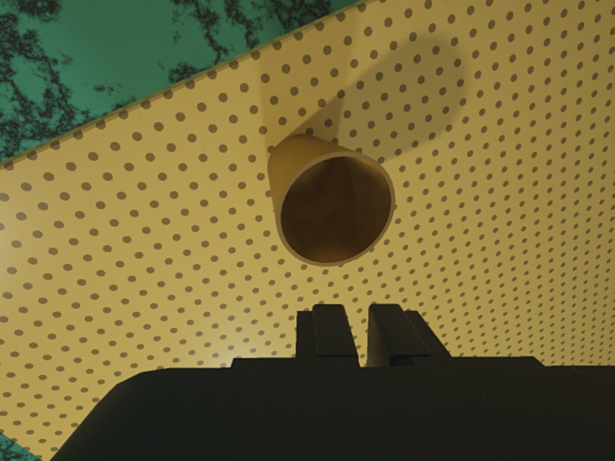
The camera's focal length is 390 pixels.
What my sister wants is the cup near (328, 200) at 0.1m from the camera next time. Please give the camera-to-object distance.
The distance from the camera to the cup near (328, 200) is 0.325m.
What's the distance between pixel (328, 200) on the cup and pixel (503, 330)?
The Euclidean distance from pixel (328, 200) on the cup to pixel (503, 330) measures 0.348m.
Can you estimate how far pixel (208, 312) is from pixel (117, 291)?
A straight line from pixel (117, 291) to pixel (208, 312) would be 0.083m long.
